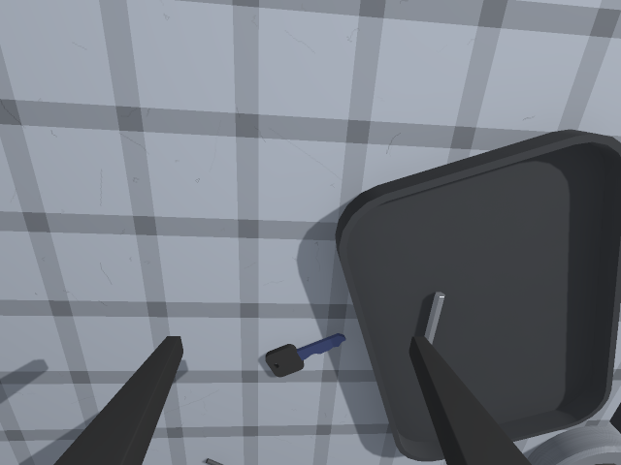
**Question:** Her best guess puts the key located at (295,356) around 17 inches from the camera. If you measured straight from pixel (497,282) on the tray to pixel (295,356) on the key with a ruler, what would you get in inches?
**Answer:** 5.4

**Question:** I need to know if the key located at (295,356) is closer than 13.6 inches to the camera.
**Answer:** Yep

